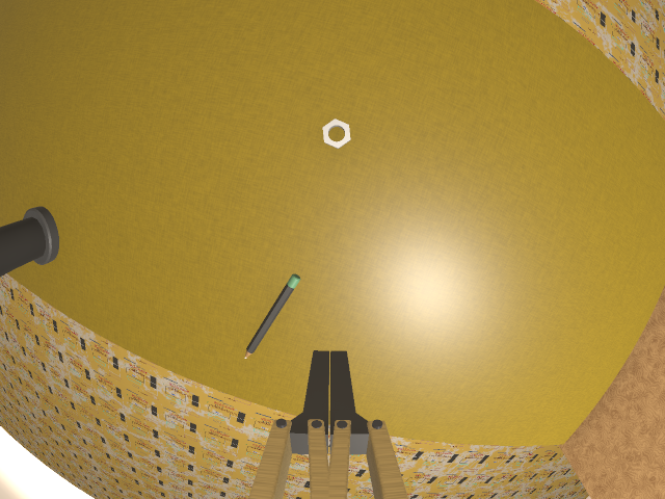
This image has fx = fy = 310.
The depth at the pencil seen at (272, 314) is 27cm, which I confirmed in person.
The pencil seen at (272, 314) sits 27cm from the camera.
